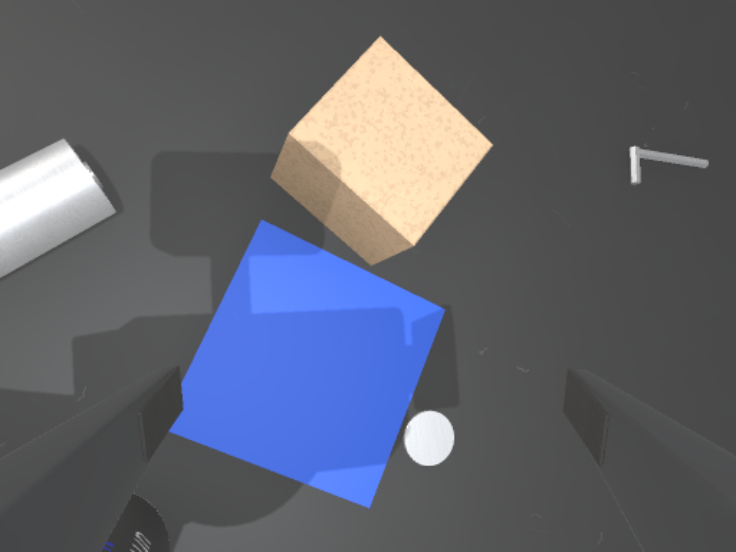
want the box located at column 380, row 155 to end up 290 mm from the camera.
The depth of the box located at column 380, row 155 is 208 mm.
